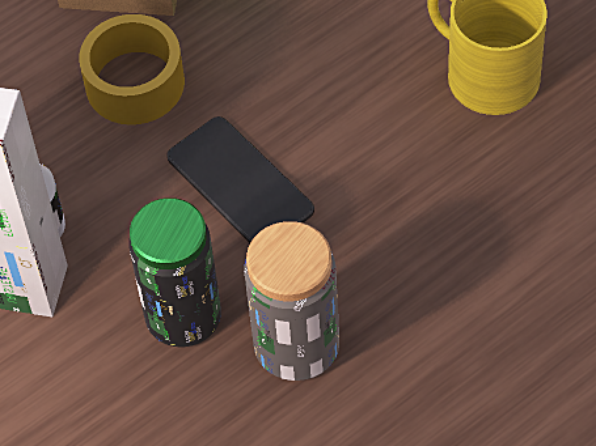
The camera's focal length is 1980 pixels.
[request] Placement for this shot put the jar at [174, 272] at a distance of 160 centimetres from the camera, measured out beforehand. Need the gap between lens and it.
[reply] 160 centimetres.
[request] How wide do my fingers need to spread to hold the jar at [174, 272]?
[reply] Around 6 centimetres.
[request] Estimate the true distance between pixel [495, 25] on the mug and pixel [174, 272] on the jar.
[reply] Around 43 centimetres.
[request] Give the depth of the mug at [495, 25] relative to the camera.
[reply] Around 183 centimetres.
